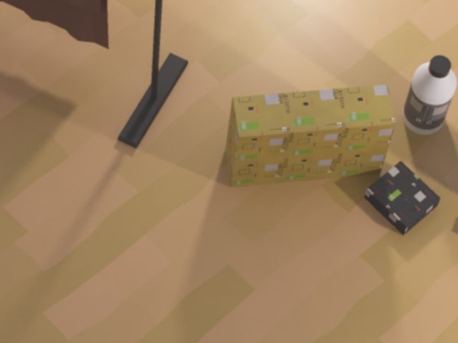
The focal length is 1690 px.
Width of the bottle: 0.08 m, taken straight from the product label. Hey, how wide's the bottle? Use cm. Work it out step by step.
Physical size = 8.0 cm (from the question)
There's nothing to calculate: the width is 8.0 cm.
